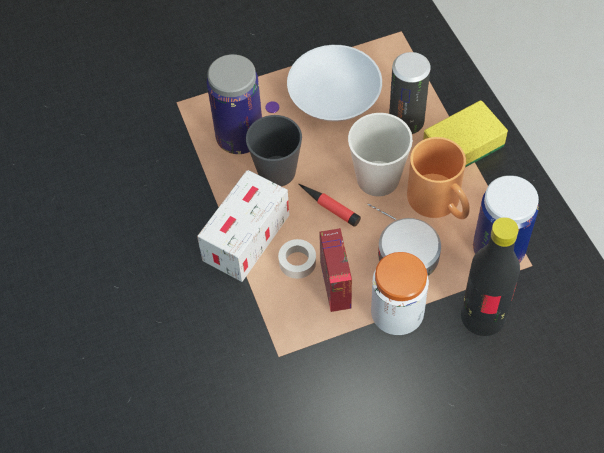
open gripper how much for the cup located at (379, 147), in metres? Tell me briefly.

Somewhere near 0.09 m.

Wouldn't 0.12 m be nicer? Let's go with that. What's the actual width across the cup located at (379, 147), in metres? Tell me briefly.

My estimate is 0.09 m.

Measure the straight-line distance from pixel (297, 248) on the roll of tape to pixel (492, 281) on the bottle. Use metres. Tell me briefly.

About 0.31 m, straight-line.

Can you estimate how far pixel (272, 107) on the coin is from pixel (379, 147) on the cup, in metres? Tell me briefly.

Straight line: 0.19 m.

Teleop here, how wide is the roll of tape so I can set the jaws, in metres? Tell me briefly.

Roughly 0.05 m.

